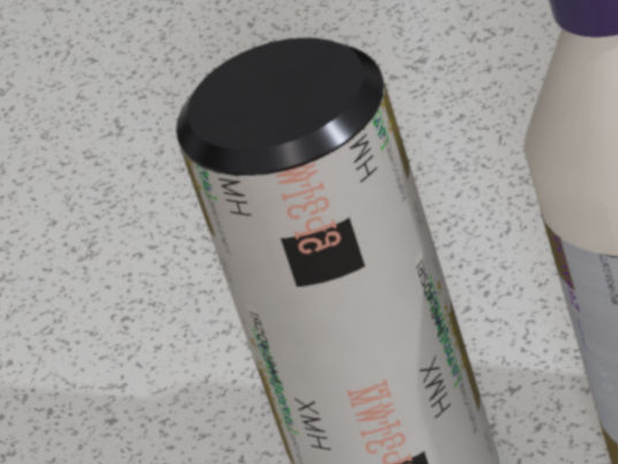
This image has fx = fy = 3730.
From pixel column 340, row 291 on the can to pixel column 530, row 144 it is 6 cm.
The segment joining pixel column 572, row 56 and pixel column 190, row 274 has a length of 24 cm.
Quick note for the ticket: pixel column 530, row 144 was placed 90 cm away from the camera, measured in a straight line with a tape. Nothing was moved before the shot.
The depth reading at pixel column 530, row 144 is 90 cm.
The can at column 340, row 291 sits 92 cm from the camera.
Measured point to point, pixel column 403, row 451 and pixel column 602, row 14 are 15 cm apart.
